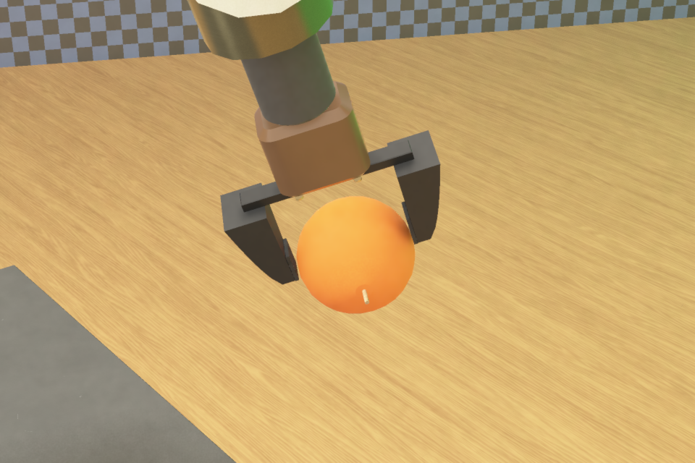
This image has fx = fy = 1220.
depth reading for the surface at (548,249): 282.2cm.
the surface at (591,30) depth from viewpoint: 435.4cm.
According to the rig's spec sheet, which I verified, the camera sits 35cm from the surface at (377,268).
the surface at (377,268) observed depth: 35cm.
